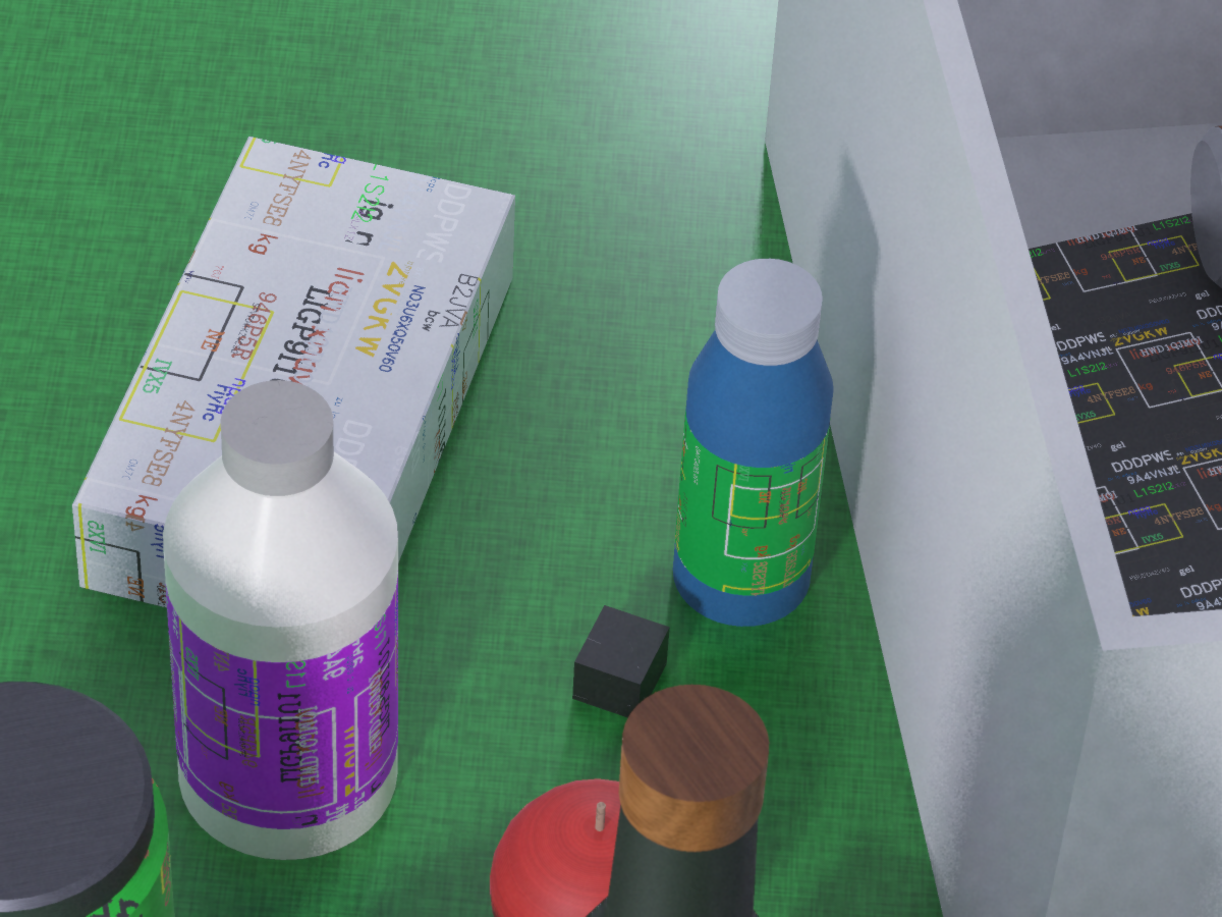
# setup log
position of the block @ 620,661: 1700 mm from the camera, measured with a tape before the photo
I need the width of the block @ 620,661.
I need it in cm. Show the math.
Depth = 170.0 cm (given)
Endpoints: (581, 649), (660, 676)
Size in pixels = √((660 - 581)² + (676 - 649)²) = 83 px
Focal length ≈ 4000 px
True size = depth × size in pixels / focal length = 170.0 × 83 / 4000 = 3.5 cm
